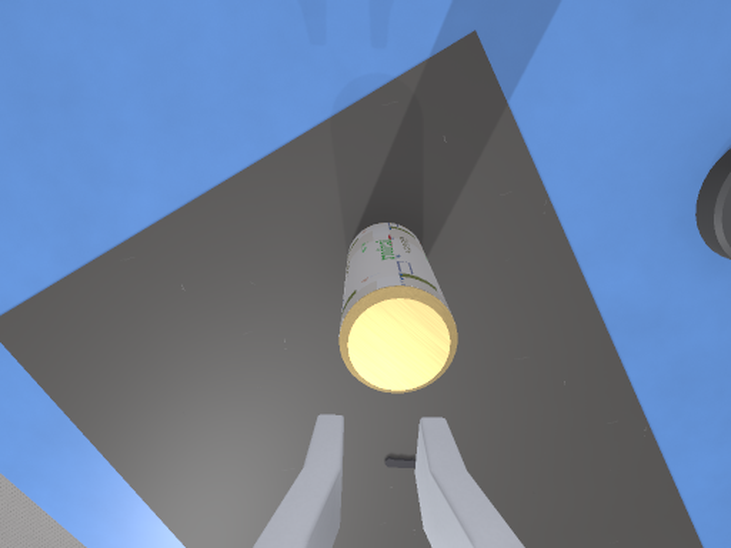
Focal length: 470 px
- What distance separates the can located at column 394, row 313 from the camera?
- Close to 8 inches.
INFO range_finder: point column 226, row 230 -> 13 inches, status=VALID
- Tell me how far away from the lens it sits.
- That's 13 inches.
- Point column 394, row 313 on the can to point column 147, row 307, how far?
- I get 8.9 inches.
